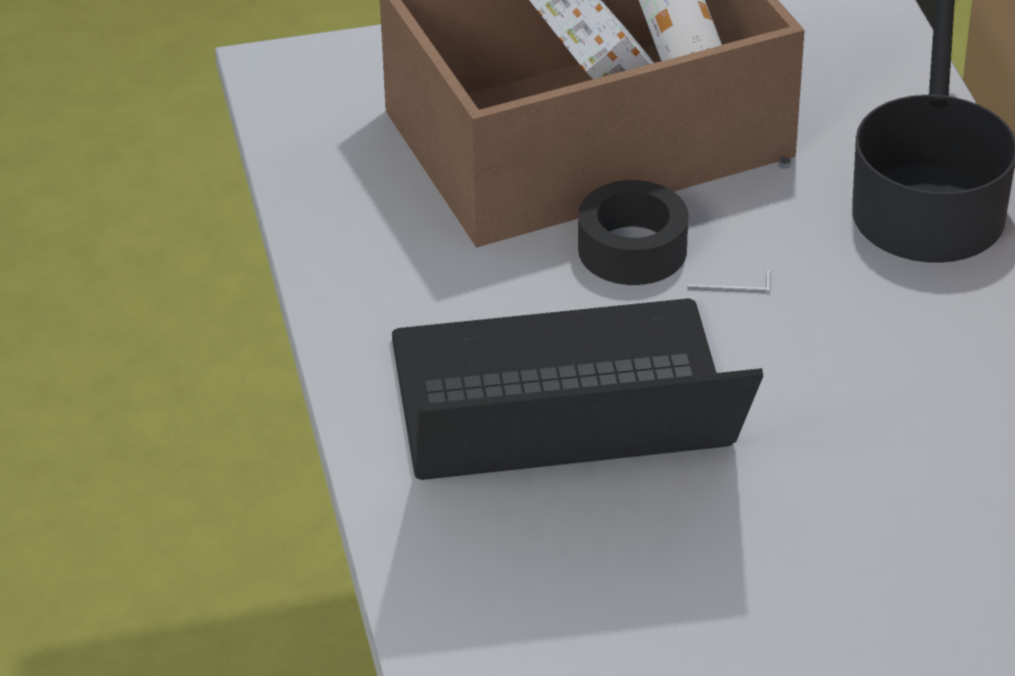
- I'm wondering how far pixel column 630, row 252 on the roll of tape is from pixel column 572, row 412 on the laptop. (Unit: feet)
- Roughly 1.2 feet
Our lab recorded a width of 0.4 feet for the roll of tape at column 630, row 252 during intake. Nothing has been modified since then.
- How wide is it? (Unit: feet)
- 0.4 feet
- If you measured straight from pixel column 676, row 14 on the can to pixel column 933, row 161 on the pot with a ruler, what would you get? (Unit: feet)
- Roughly 1.2 feet
